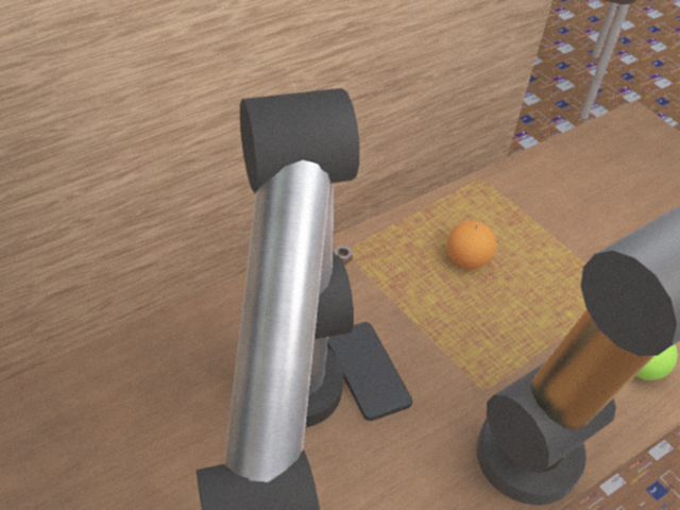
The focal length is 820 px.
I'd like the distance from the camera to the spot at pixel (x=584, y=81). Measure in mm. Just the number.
2927

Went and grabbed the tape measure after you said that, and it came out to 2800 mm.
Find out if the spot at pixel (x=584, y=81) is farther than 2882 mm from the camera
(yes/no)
no

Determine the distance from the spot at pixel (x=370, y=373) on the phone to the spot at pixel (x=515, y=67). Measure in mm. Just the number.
873

